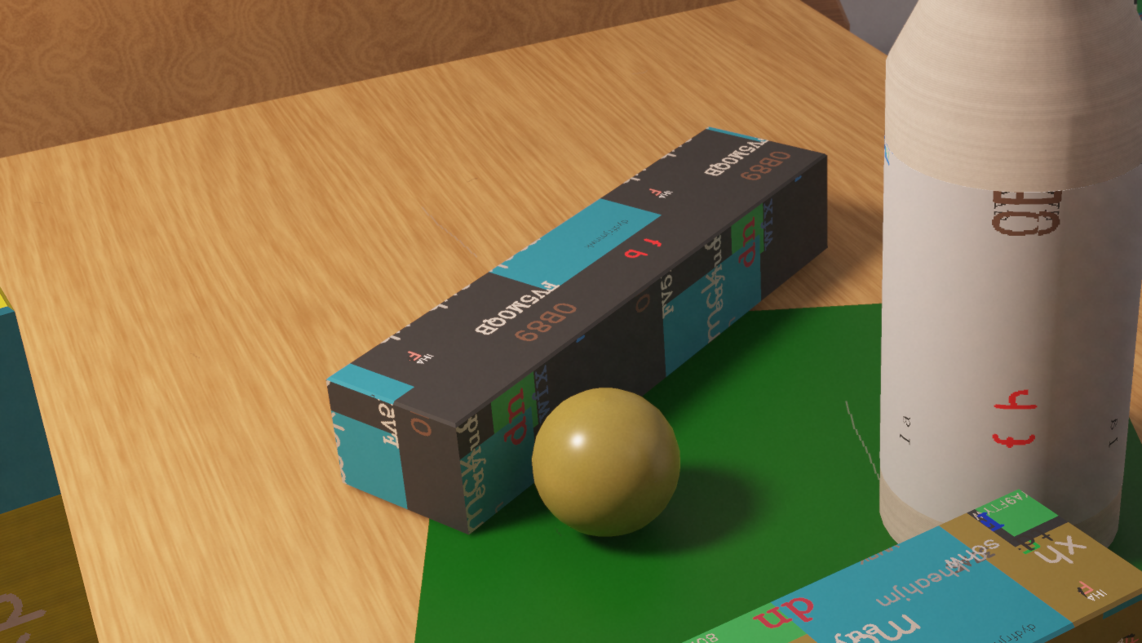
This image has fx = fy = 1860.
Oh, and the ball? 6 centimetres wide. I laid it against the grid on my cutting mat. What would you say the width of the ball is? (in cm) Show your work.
True span ≈ 6.0 cm (as stated)
No estimate is needed, so the answer is 6.0 cm.
